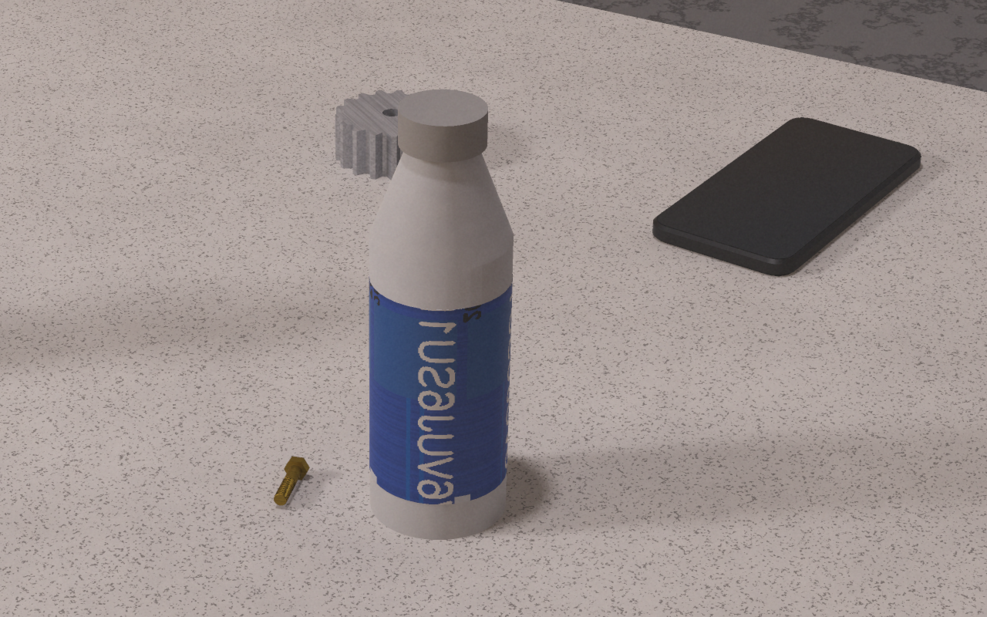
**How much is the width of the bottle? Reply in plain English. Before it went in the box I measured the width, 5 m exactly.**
About 5 centimetres, going by the photo. Is 5 m a typo?

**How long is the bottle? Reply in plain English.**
I'd put the bottle at 16 centimetres.

